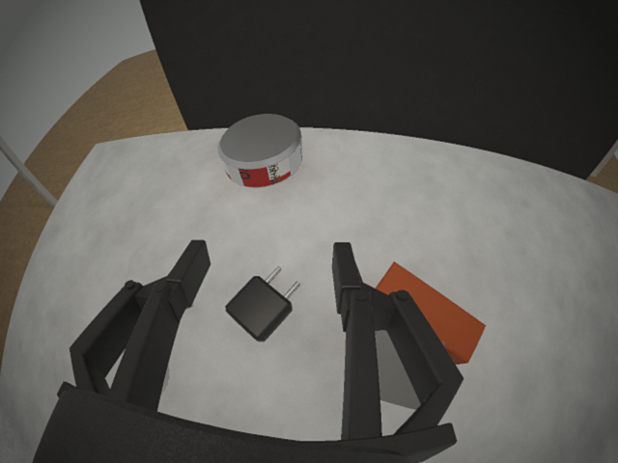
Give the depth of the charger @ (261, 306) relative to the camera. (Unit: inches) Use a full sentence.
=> The depth at the charger @ (261, 306) is 6.8 in.
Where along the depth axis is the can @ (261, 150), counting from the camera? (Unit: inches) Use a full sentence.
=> The range from the camera to the can @ (261, 150) is 8.8 in.
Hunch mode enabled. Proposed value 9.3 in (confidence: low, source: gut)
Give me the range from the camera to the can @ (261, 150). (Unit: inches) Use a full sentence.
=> Seen from the camera, the can @ (261, 150) lies at a depth of 8.8 in.
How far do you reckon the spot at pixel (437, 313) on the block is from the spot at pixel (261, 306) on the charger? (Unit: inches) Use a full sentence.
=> The spot at pixel (437, 313) on the block and the spot at pixel (261, 306) on the charger are 4.7 in apart.
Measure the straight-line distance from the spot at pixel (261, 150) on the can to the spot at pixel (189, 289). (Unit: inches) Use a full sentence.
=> Going straight from the spot at pixel (261, 150) on the can to the spot at pixel (189, 289) covers 6.3 in.
